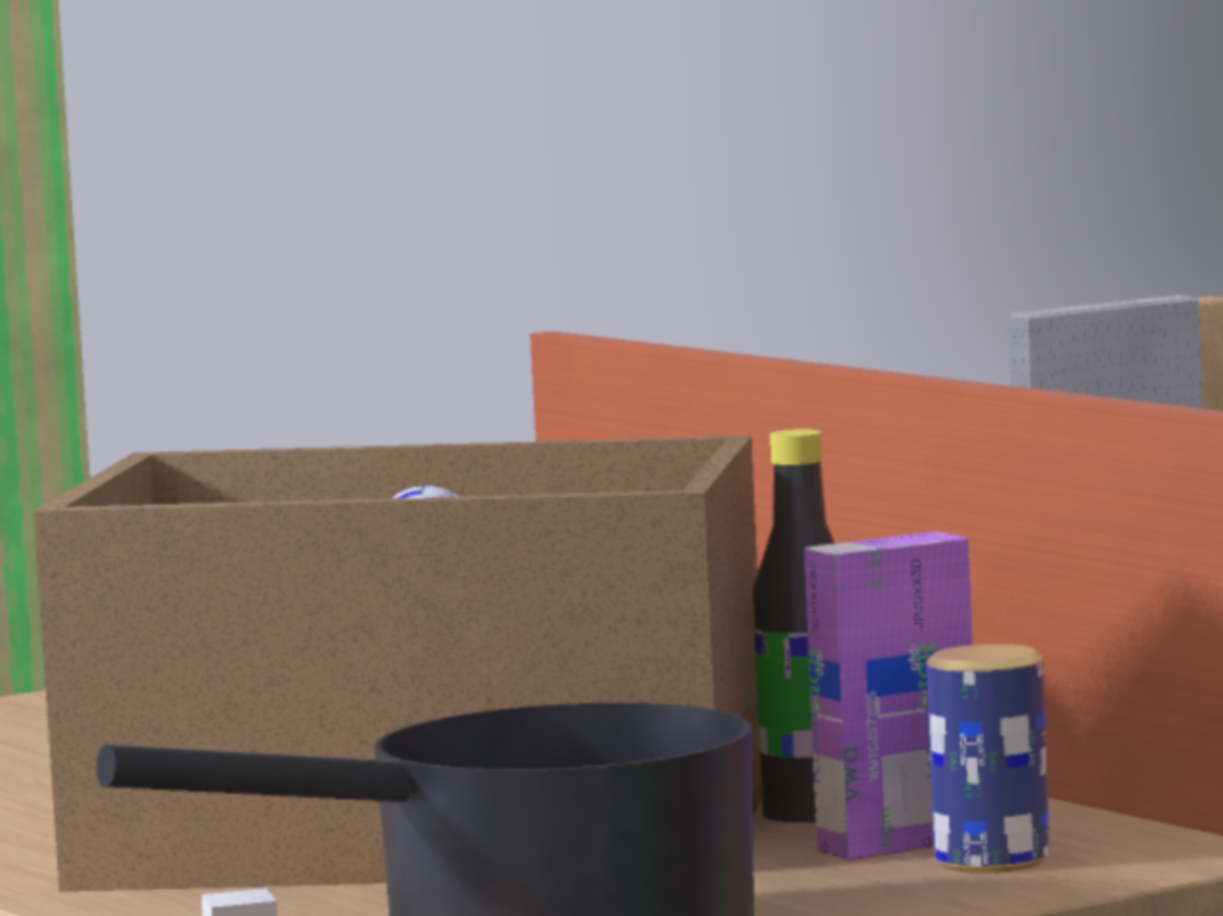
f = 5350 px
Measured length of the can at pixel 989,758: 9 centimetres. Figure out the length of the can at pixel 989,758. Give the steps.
Physical size ≈ 9.0 cm (as stated)
There's nothing to calculate: the length is 9.0 cm.
